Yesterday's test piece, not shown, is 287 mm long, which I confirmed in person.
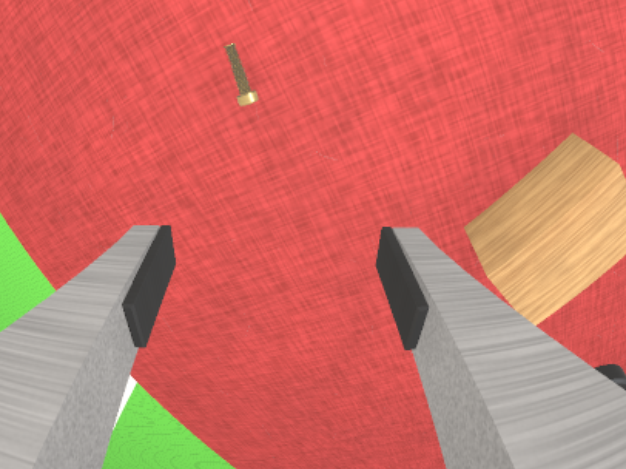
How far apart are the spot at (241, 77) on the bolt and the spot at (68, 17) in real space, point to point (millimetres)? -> 103 mm.
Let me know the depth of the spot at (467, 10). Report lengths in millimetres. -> 141 mm.
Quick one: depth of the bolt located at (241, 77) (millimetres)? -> 158 mm.
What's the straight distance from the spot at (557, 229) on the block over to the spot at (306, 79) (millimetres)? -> 130 mm.
